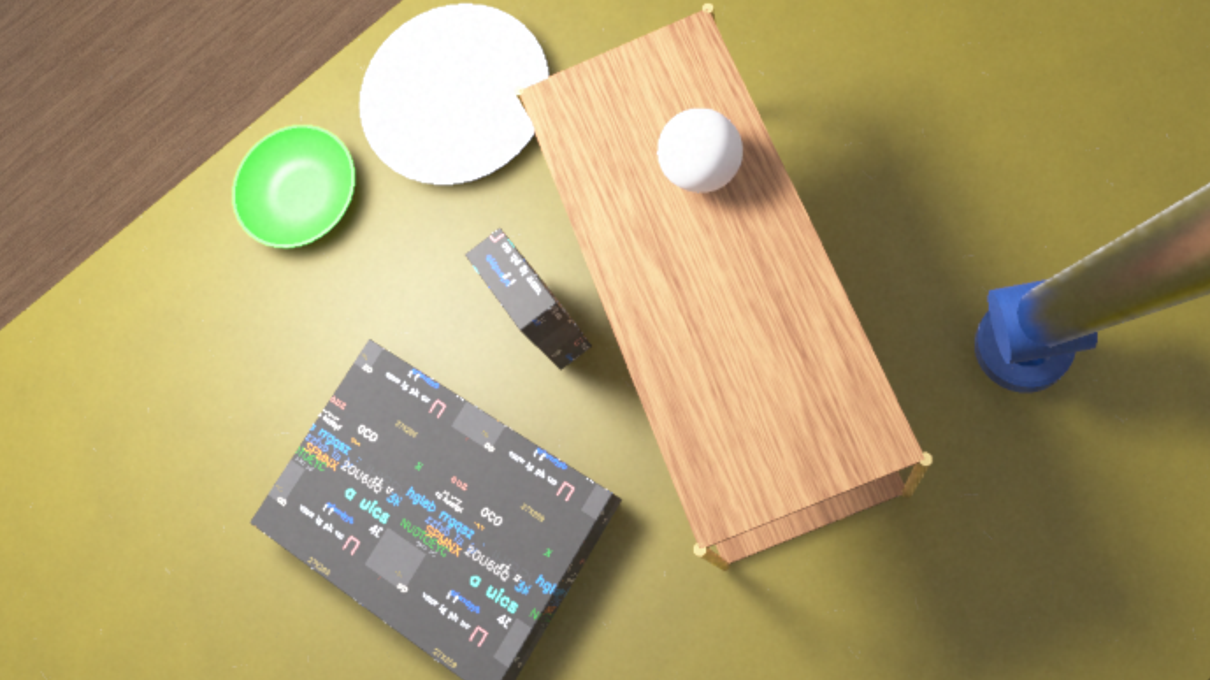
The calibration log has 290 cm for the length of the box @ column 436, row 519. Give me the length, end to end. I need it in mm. I think there's been a mix-up: it looks like 289 millimeters, not 290 cm.
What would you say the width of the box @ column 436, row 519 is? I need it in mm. About 204 millimeters.
